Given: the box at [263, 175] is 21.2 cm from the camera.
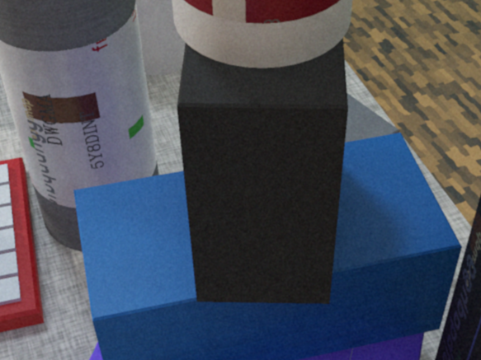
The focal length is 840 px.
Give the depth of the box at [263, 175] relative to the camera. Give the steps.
Depth ≈ 21.2 cm (your figure)
No estimate is needed, so the answer is 21.2 cm.
